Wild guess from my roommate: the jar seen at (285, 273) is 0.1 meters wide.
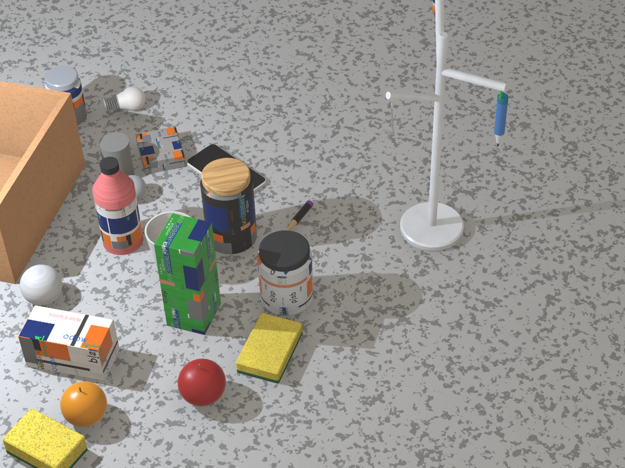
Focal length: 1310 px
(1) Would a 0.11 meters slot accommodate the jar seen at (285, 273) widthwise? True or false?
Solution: True
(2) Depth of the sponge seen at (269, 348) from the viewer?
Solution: Looks like 2.06 meters.
